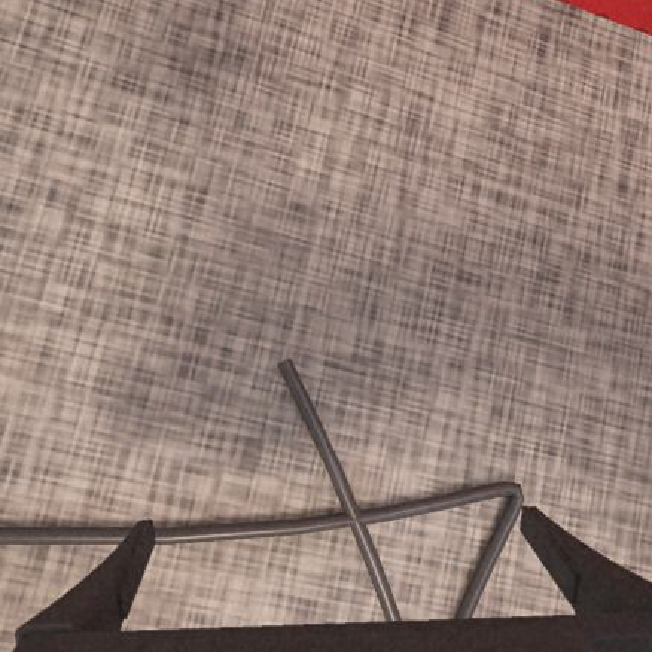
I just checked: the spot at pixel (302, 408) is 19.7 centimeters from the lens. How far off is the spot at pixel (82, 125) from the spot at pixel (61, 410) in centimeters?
The distance from the spot at pixel (61, 410) to the spot at pixel (82, 125) is 10.7 centimeters.
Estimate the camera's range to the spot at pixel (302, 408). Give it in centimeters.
The spot at pixel (302, 408) sits 19.7 centimeters from the camera.
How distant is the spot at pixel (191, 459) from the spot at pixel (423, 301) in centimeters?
A string stretched from the spot at pixel (423, 301) to the spot at pixel (191, 459) would measure 11.1 centimeters.
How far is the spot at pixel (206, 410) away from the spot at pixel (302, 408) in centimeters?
The direct distance between the spot at pixel (206, 410) and the spot at pixel (302, 408) works out to 3.6 centimeters.
